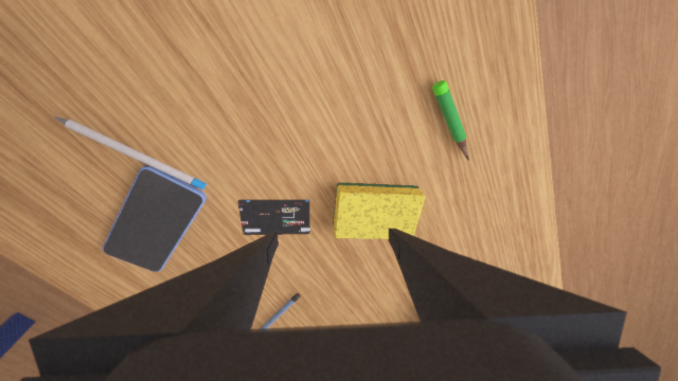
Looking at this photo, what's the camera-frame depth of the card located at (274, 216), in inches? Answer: 13.3 inches
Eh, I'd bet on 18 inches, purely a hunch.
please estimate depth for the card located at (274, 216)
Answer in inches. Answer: 13.3 inches
